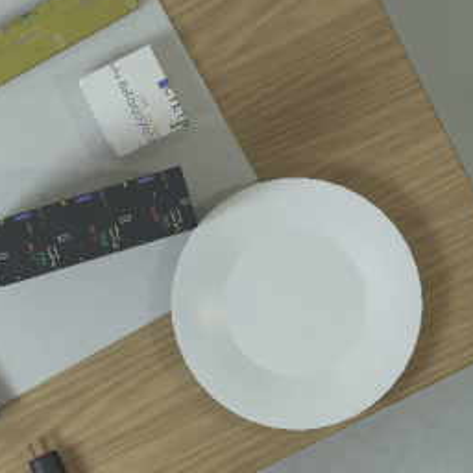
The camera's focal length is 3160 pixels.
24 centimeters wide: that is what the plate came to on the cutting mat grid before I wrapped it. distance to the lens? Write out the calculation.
Actual size = 24.0 cm (given)
Edge pixels: (172, 303), (420, 303)
Size in the image = 420 - 172 = 248 px
Distance = focal length × actual size / size in the image = 3160 × 24.0 / 248 = 305.8 cm
